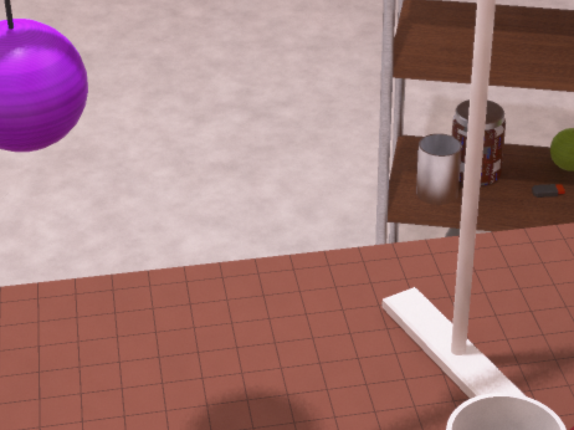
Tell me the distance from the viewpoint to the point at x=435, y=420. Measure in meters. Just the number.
0.905
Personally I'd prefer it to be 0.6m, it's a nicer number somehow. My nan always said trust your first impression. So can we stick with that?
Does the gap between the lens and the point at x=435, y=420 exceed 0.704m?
yep
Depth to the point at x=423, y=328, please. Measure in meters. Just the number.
0.968
